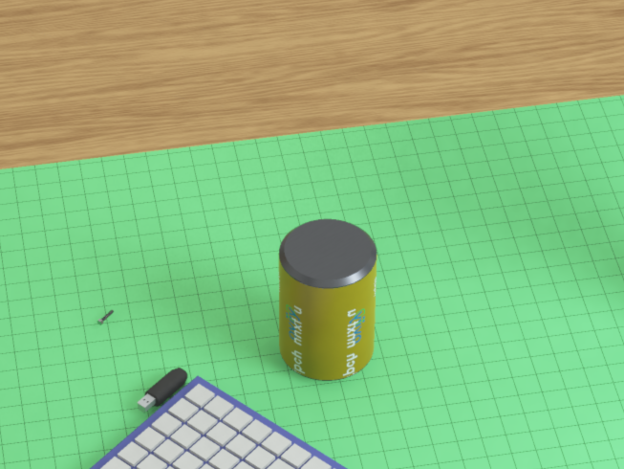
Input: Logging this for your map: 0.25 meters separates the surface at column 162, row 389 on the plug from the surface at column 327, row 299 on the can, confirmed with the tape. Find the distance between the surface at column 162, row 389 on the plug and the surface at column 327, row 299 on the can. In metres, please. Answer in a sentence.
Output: From the surface at column 162, row 389 on the plug to the surface at column 327, row 299 on the can it is 0.25 meters.
